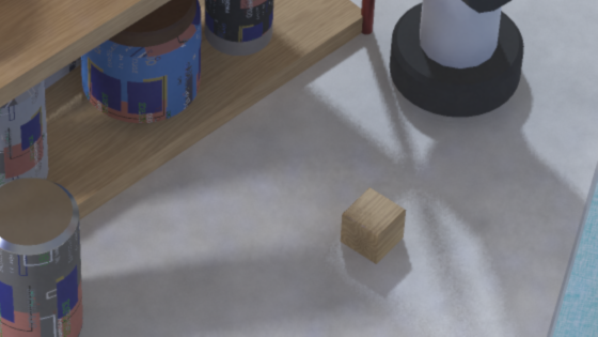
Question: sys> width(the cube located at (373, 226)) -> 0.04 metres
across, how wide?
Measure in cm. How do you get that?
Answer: Real size = 4.0 cm (as stated)
So the width is 4.0 cm.
